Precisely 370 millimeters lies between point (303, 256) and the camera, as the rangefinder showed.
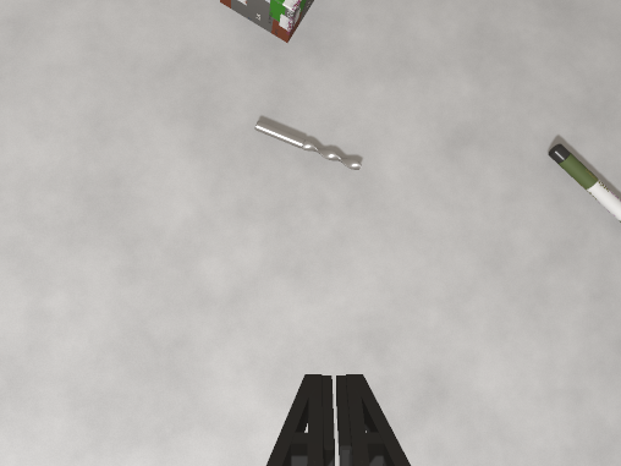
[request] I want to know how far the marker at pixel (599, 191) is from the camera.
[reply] 398 millimeters
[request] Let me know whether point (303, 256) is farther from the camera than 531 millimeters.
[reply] No
